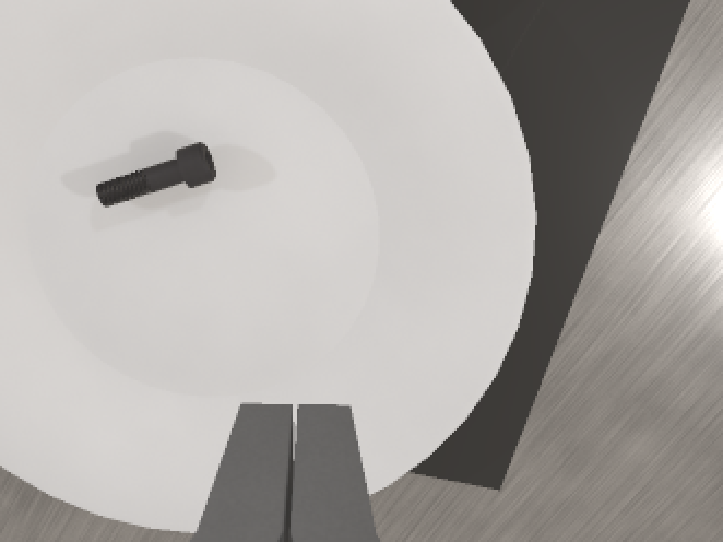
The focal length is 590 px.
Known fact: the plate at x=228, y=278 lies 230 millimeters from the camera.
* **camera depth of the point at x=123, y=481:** 240 millimeters
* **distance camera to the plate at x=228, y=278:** 230 millimeters
